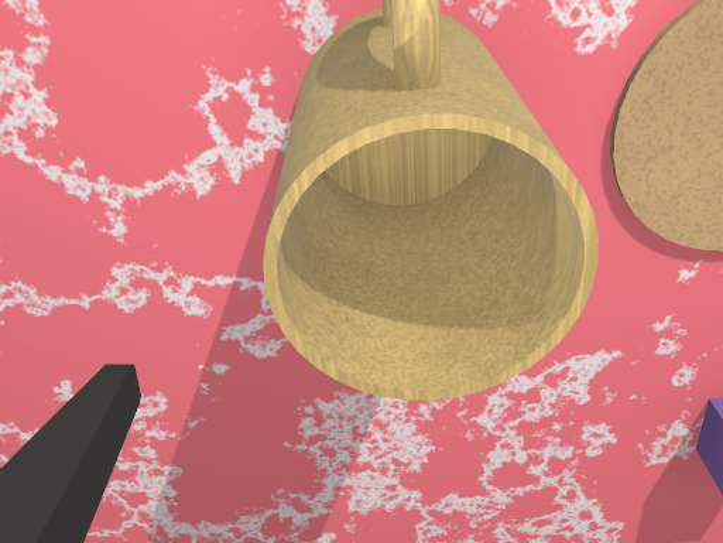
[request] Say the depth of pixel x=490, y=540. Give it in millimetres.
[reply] 368 millimeters
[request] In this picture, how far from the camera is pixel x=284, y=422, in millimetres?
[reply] 320 millimeters
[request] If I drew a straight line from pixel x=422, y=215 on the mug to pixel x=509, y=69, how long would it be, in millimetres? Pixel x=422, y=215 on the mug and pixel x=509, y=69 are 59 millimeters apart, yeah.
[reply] 59 millimeters
